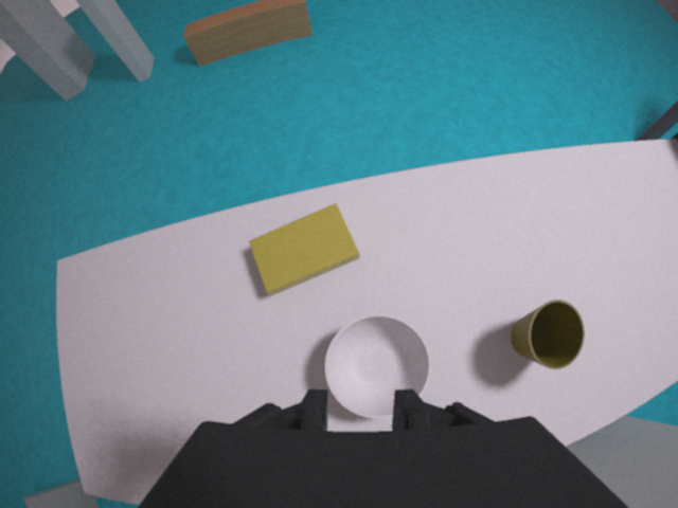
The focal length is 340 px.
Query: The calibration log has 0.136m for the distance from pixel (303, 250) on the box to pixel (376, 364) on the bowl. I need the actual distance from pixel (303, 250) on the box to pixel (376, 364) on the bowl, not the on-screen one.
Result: 0.136m
